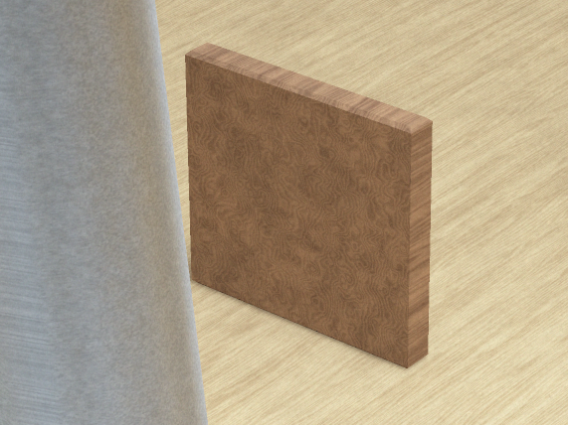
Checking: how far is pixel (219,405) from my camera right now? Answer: 245.9 centimetres
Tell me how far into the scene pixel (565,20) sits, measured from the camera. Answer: 319.7 centimetres
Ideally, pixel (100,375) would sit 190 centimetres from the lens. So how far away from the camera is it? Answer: 62.8 centimetres
